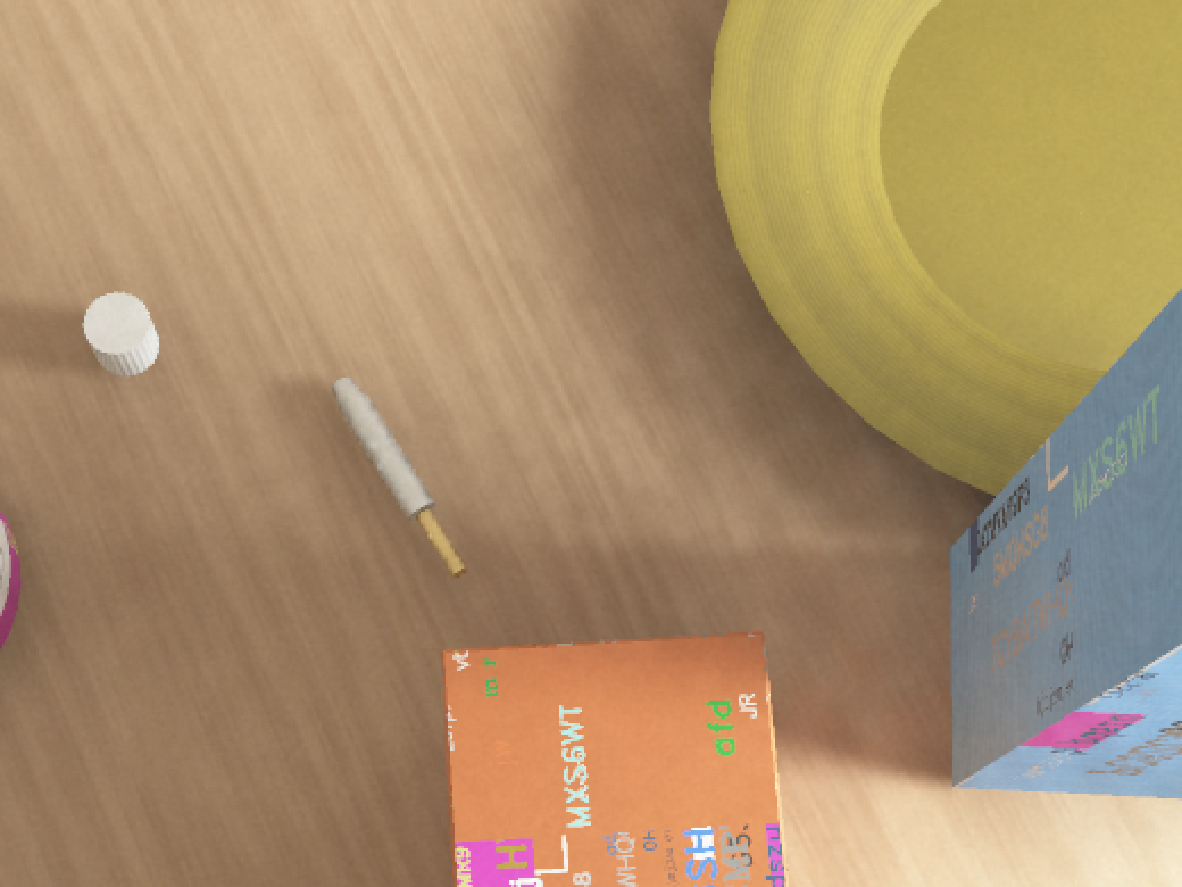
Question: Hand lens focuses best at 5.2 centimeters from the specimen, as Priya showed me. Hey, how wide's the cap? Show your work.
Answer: Depth ≈ 49.0 cm
Edge pixels: (92, 346), (151, 321)
Span in the image = √((151 − 92)² + (346 − 321)²) = 64 px
Focal length ≈ 2060 px
Real span = depth × span in the image / focal length = 49.0 × 64 / 2060 = 1.5 cm
